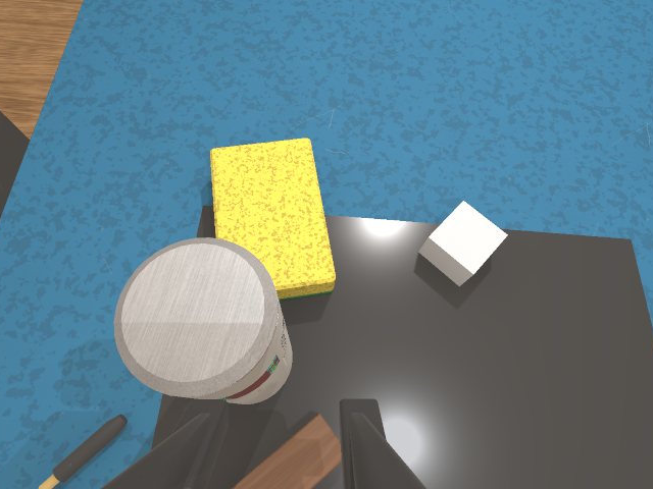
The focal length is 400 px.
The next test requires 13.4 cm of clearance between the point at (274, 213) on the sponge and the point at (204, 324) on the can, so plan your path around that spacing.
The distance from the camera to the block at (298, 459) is 21.4 cm.
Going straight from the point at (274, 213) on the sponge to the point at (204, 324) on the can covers 14 cm.
